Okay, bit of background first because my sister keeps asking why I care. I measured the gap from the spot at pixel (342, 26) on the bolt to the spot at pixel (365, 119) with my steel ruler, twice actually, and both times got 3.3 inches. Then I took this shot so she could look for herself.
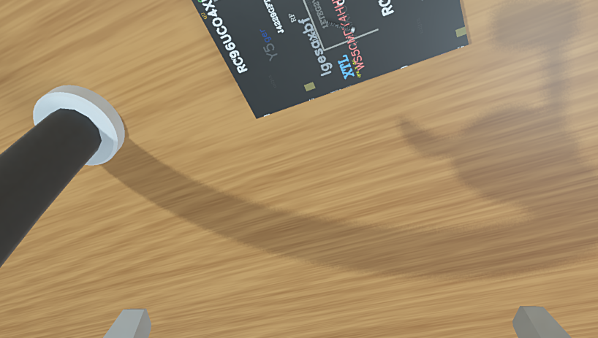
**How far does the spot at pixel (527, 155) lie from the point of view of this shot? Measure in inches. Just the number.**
12.6

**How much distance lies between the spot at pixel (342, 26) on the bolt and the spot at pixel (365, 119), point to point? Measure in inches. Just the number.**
3.3

